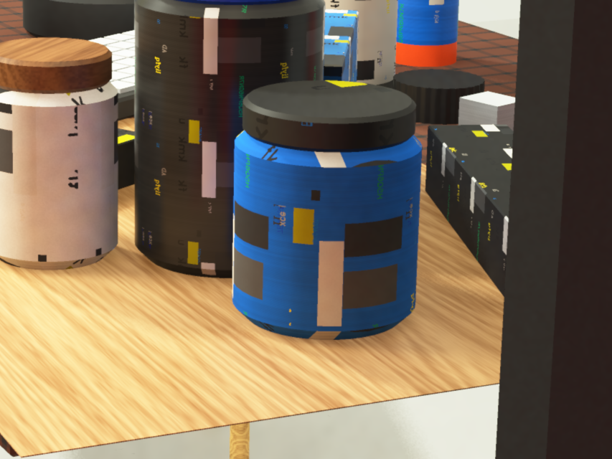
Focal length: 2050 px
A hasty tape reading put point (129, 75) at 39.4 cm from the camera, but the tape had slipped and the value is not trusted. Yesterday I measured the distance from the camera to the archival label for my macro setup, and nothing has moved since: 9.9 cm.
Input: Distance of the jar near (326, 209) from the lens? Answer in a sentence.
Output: In camera coordinates, the jar near (326, 209) has a depth of 85.8 cm.
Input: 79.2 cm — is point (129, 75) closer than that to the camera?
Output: No.
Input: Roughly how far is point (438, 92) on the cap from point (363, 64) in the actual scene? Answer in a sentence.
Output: The segment joining point (438, 92) on the cap and point (363, 64) has a length of 5.7 cm.
